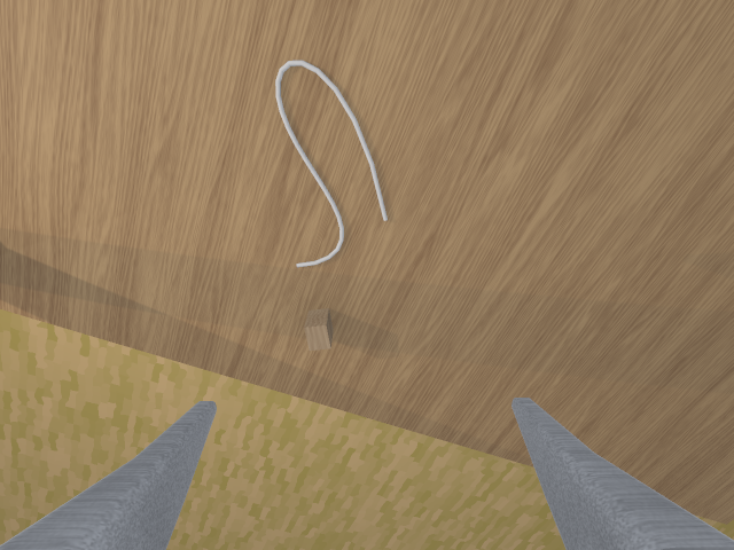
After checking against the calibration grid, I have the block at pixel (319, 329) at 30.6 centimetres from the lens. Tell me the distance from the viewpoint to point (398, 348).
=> approximately 35.1 centimetres
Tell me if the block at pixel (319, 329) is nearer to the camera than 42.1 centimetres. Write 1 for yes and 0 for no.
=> 1
